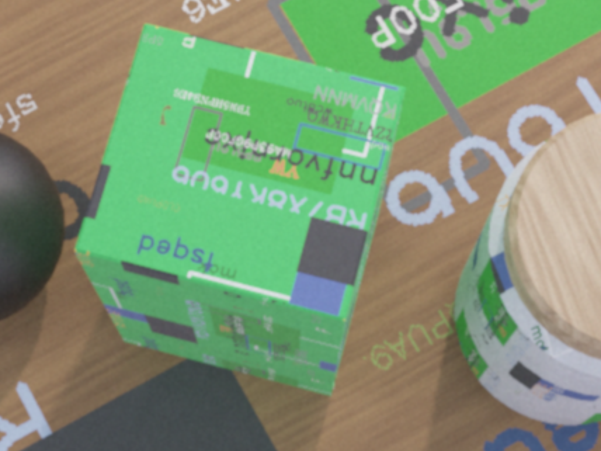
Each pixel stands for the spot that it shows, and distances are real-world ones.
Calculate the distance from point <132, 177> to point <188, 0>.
16.4 centimeters

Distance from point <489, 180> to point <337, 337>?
13.9 centimeters

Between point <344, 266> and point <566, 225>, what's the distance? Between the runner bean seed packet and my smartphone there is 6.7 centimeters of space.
6.2 centimeters

